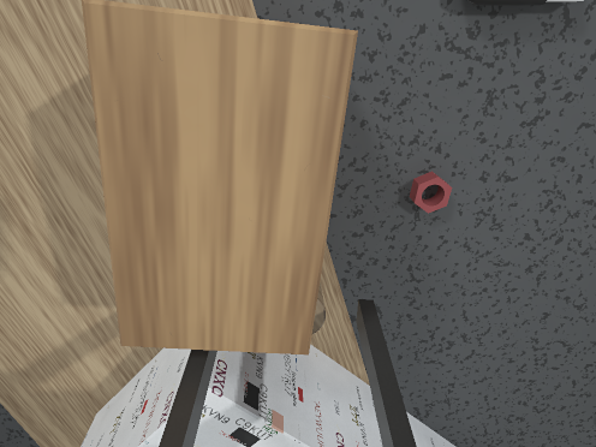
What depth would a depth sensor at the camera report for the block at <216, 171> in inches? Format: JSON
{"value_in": 3.8}
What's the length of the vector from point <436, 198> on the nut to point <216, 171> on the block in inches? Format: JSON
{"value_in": 5.1}
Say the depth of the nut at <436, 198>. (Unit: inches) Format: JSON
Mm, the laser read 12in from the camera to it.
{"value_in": 12}
